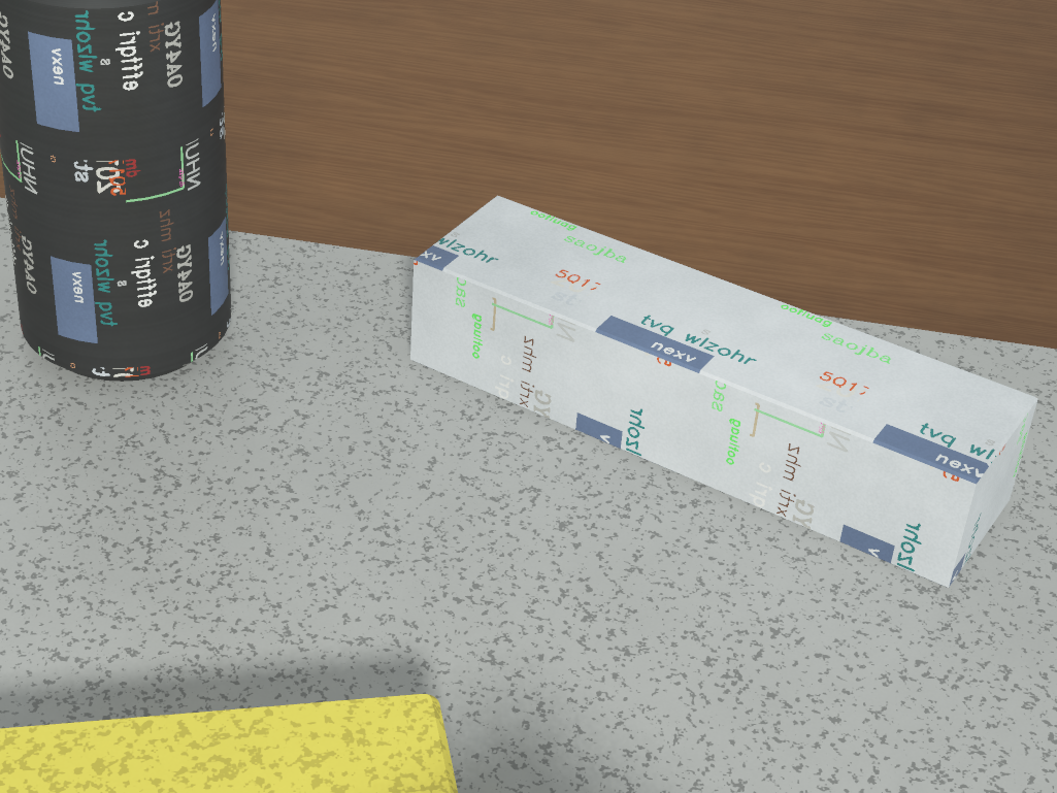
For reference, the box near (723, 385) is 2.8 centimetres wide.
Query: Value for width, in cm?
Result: 2.8 centimetres
